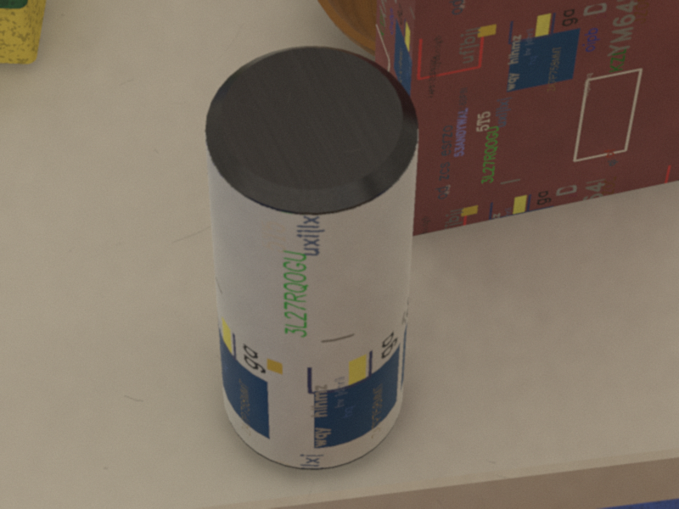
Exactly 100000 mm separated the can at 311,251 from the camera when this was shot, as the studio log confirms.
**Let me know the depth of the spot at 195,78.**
around 710 mm

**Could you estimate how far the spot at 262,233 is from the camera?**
around 530 mm

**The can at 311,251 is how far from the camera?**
100000 mm can't be right. It looks like about 531 mm.

